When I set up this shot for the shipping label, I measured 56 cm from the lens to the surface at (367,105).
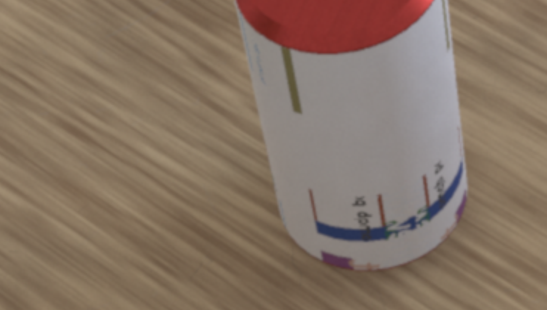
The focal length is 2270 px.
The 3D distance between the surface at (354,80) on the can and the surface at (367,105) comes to 1 cm.
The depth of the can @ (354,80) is 55 cm.
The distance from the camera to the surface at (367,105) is 56 cm.
